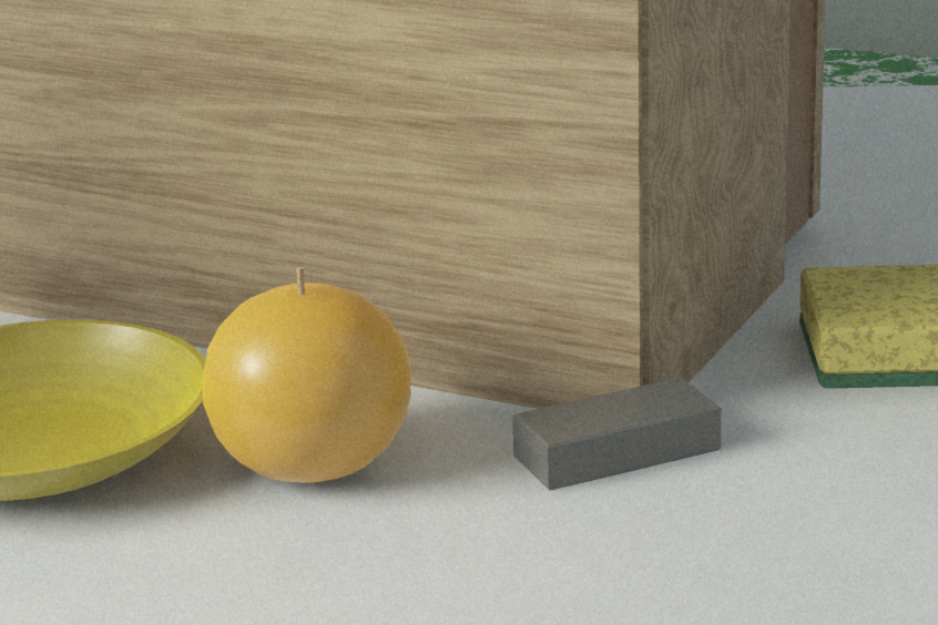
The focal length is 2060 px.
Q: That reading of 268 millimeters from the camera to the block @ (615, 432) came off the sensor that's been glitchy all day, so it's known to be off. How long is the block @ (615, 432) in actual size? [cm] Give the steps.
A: Distance from the camera ≈ 78.4 cm
Edge pixels: (513, 456), (720, 410)
Size in pixels = √((720 − 513)² + (456 − 410)²) = 212 px
Physical size = distance from the camera × size in pixels / focal length = 78.4 × 212 / 2060 = 8.1 cm
